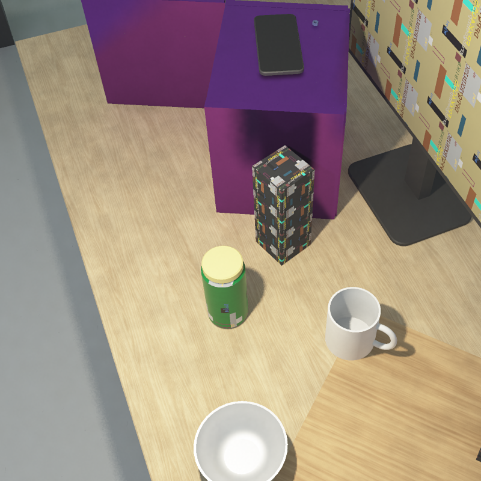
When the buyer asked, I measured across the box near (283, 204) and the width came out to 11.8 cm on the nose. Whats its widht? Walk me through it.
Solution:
Physical size ≈ 11.8 cm (as stated)
No estimate is needed, so the answer is 11.8 cm.
